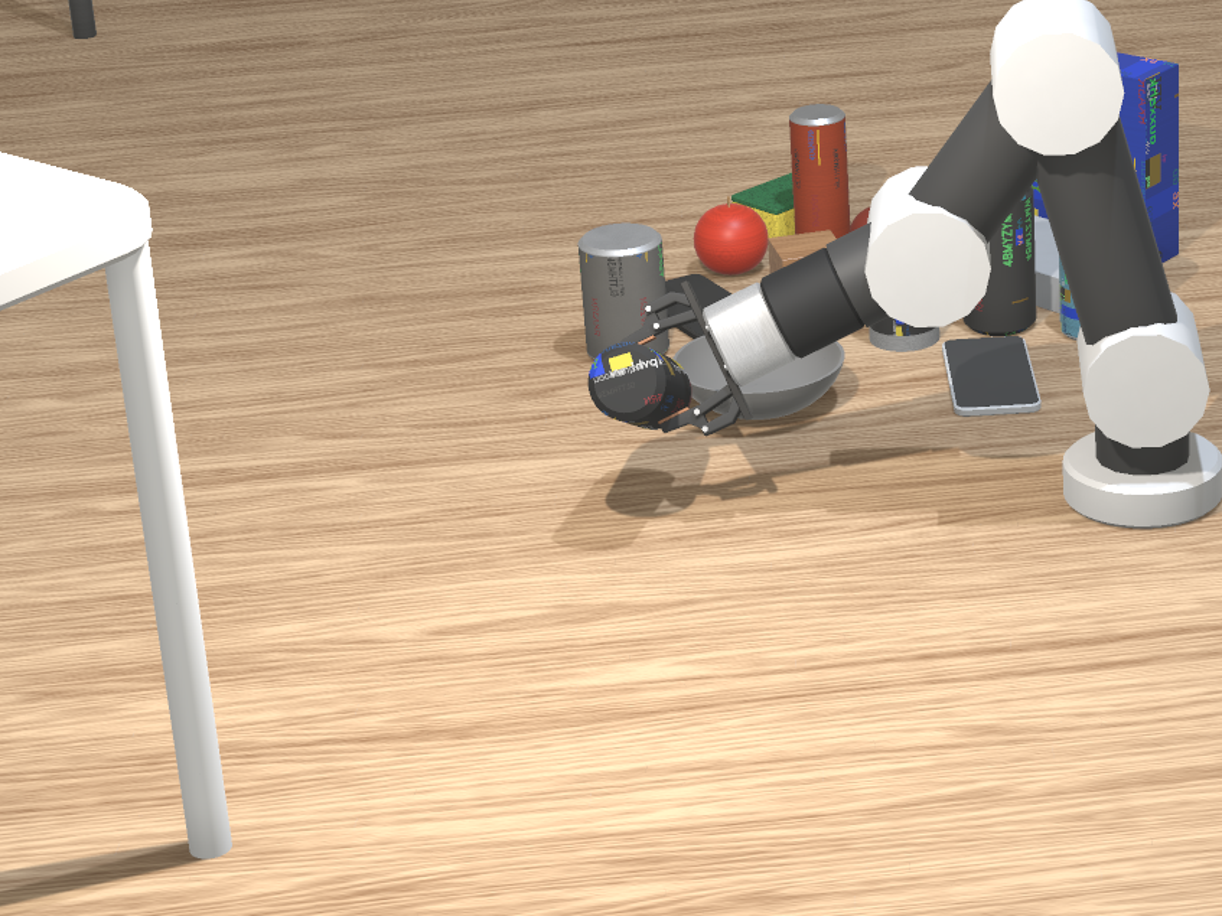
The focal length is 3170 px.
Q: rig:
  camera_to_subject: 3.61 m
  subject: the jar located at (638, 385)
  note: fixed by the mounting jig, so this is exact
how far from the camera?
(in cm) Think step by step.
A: Depth = 361.0 cm (your figure)
So the depth is 361.0 cm.
